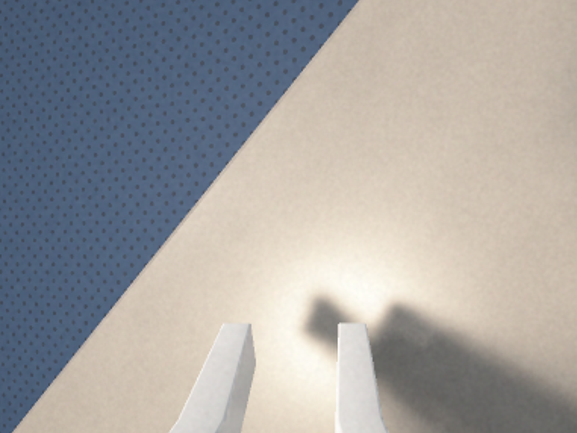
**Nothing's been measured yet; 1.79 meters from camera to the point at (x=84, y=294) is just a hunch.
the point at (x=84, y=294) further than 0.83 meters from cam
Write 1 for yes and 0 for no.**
1

